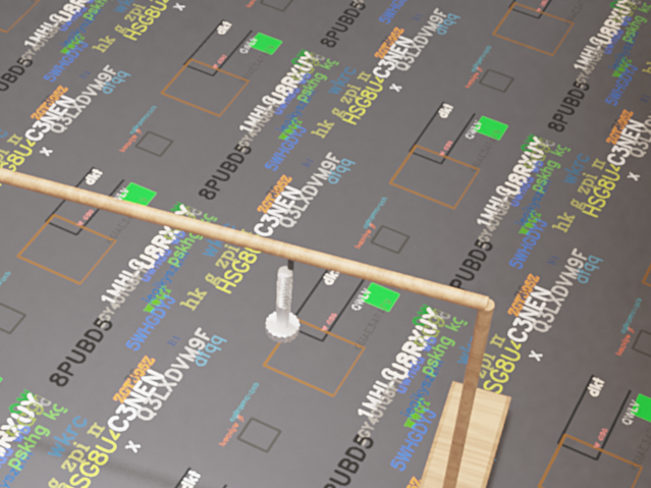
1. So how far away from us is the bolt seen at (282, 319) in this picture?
It's roughly 66.8 centimeters from the lens.
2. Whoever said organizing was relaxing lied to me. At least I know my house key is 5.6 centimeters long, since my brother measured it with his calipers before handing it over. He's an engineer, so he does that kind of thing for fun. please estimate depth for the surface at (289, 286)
65.4 centimeters.
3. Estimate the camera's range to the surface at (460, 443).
It's about 69.6 centimeters away.
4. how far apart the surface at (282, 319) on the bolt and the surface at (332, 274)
I get 19.1 centimeters.
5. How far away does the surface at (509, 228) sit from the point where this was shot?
Roughly 88.8 centimeters from the viewpoint.
